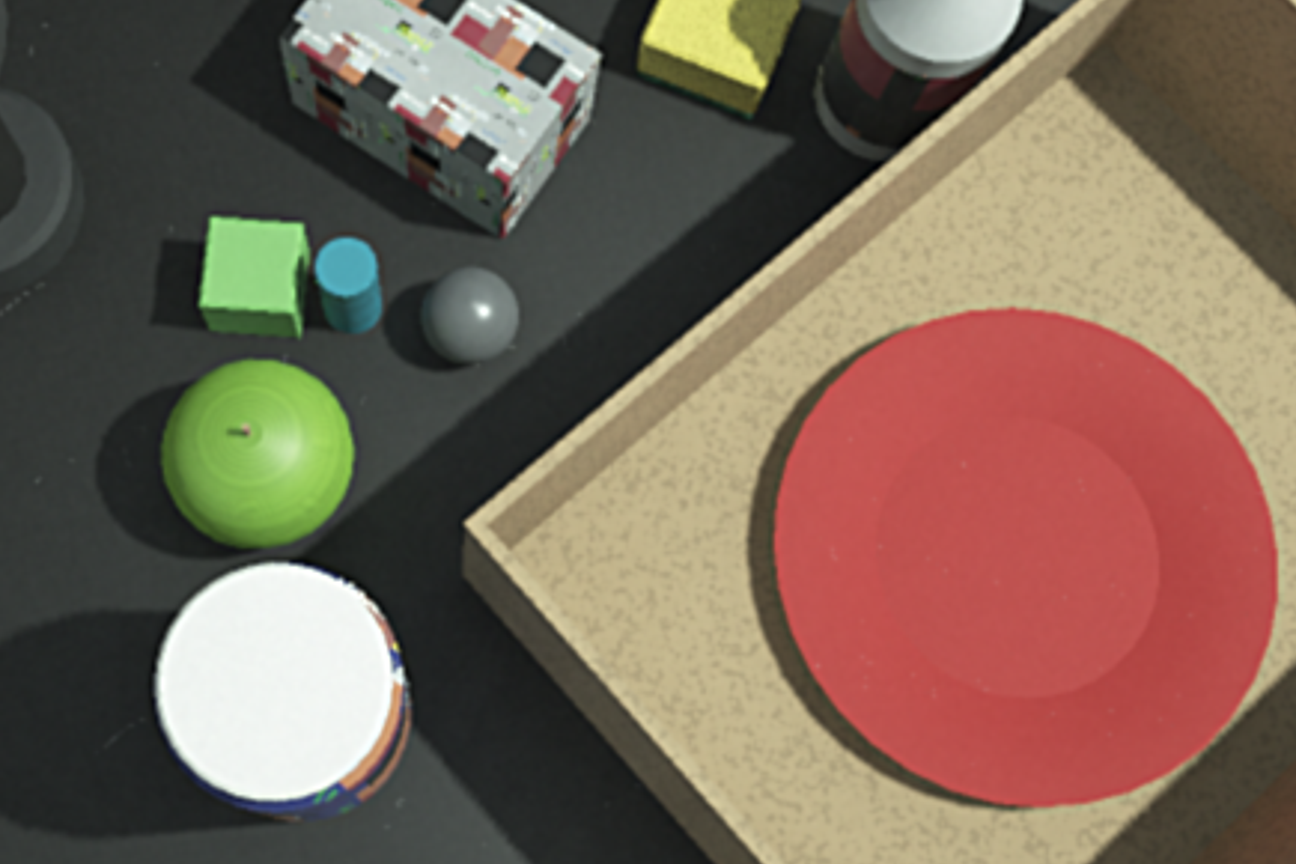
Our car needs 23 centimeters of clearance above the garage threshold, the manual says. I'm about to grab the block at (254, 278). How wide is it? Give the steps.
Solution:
Distance from the camera ≈ 78.3 cm
Opposite edges: (202, 272), (306, 282)
Span in pixels = √((306 - 202)² + (282 - 272)²) = 104 px
Focal length ≈ 1820 px
True span = distance from the camera × span in pixels / focal length = 78.3 × 104 / 1820 = 4.5 cm
